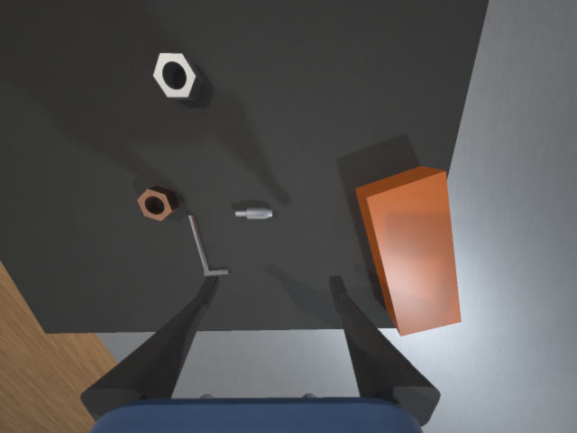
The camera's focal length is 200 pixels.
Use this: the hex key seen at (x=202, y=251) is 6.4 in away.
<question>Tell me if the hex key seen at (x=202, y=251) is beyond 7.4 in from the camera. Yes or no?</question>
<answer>No.</answer>
